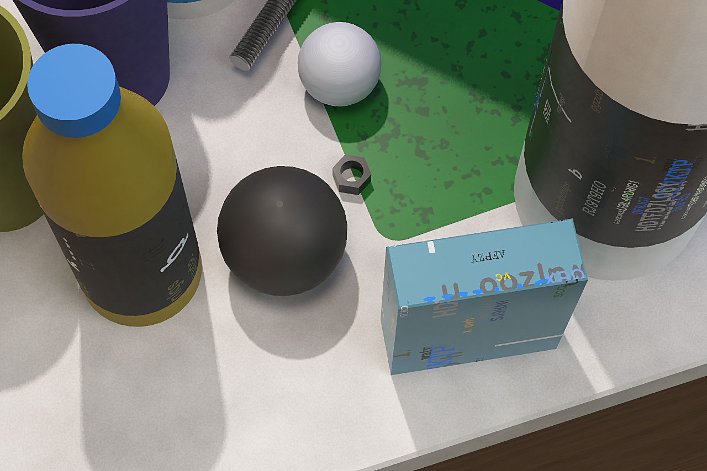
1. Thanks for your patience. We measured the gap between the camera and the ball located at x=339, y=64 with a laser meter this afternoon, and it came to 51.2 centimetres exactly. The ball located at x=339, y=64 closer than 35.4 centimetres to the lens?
no
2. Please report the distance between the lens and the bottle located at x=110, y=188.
40.5 centimetres
